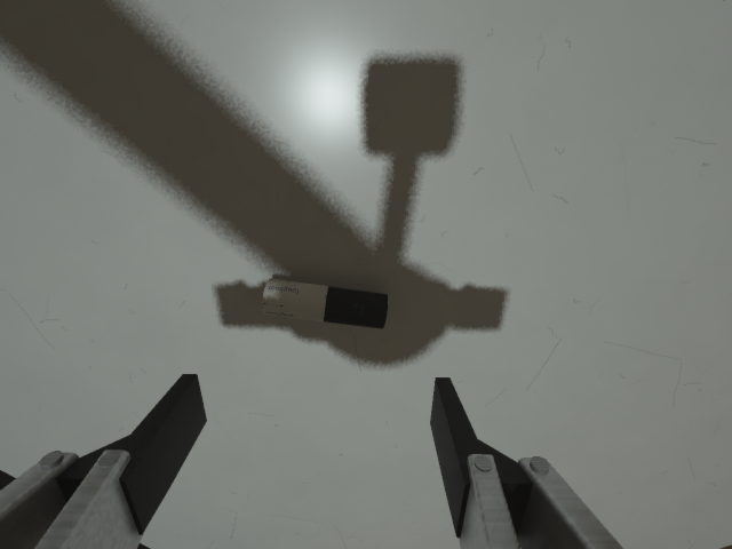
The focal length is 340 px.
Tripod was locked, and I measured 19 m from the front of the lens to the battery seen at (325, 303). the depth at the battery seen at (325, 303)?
Roughly 19.2 centimetres. The 19 m figure must have the wrong number or unit.
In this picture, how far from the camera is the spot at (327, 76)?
16.1 centimetres
